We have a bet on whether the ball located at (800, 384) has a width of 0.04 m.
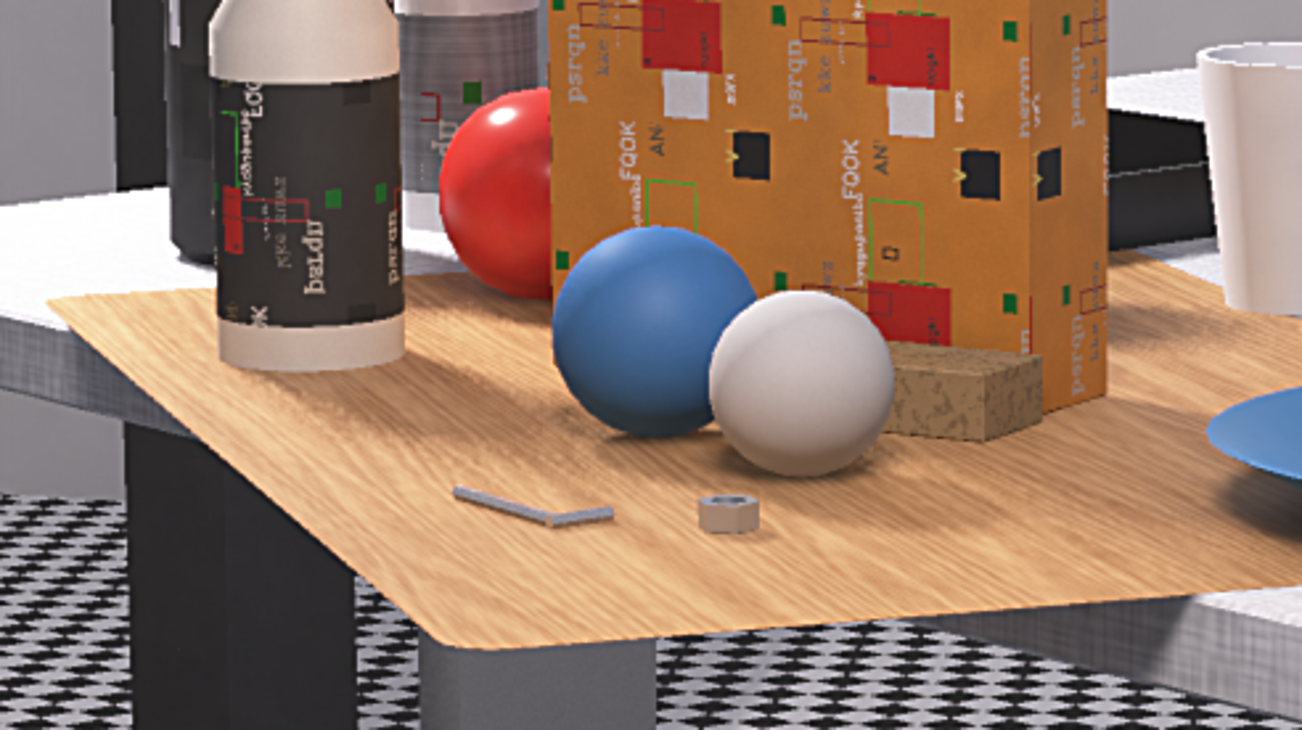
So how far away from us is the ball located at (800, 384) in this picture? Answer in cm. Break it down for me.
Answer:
Real span: about 5.5 cm
Edge pixels: (710, 383), (893, 383)
Span in pixels = 893 - 710 = 183 px
Focal length: about 5810 px
Depth = focal length * real span / span in pixels = 5810 * 5.5 / 183 = 174.6 cm
